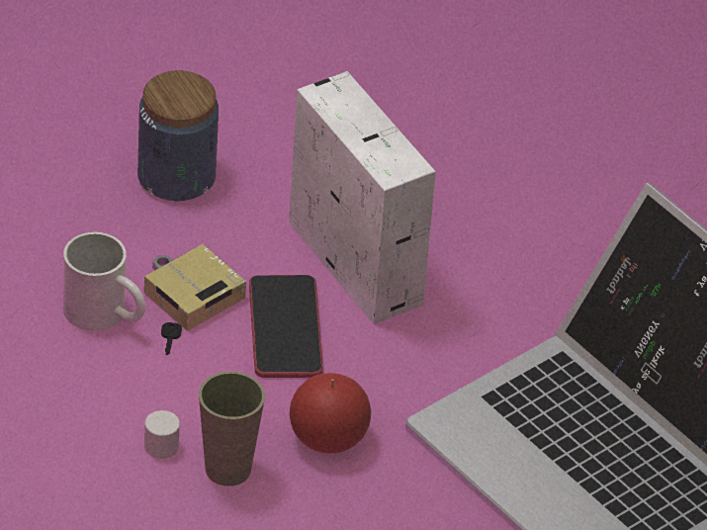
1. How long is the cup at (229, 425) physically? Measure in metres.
0.12m
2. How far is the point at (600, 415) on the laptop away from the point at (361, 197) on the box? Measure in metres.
0.33m
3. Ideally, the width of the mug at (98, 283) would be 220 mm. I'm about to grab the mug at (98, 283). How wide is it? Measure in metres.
0.07m
